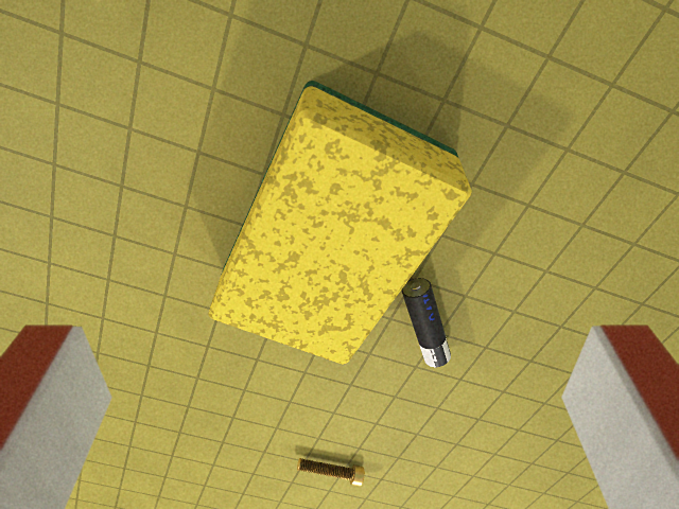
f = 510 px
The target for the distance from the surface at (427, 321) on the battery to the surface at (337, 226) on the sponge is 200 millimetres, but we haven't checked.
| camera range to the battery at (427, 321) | 245 millimetres |
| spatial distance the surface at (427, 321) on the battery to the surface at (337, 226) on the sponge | 81 millimetres |
